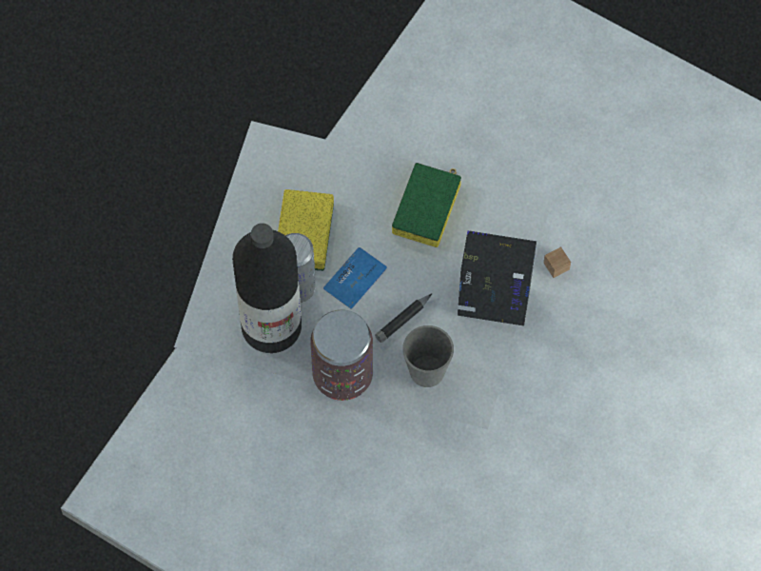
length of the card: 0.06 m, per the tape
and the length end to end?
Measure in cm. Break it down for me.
Actual size = 6.0 cm (from the question)
So the length is 6.0 cm.
